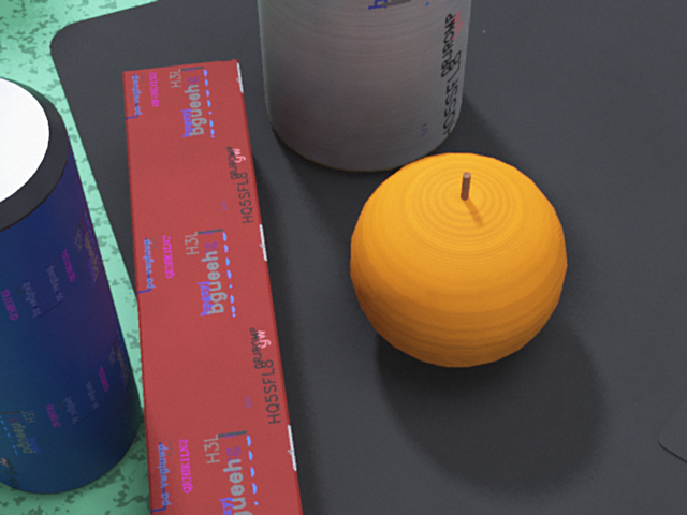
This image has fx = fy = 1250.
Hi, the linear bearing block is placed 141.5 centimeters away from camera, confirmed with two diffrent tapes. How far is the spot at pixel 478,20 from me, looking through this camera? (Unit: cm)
50.6 centimeters
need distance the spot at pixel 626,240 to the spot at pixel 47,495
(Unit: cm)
21.3 centimeters
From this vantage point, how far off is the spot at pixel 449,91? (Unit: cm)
44.1 centimeters
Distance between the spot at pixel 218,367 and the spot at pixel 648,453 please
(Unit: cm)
13.8 centimeters
